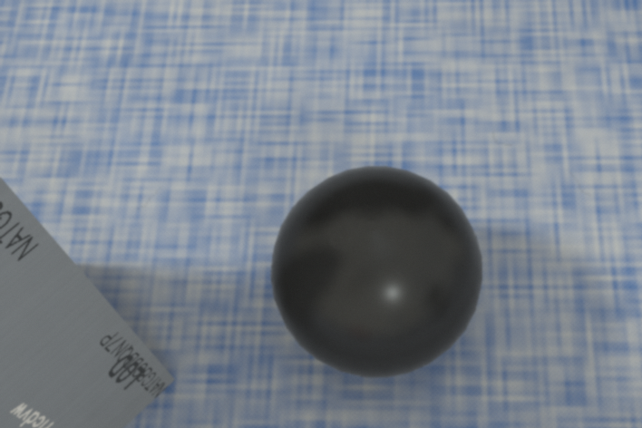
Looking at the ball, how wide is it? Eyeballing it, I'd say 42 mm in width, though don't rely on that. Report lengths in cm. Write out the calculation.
Depth ≈ 28.3 cm
Endpoints: (282, 319), (470, 225)
Size in the image = √((470 − 282)² + (319 − 225)²) = 210 px
Focal length ≈ 940 px
Actual size = depth × size in the image / focal length = 28.3 × 210 / 940 = 6.3 cm
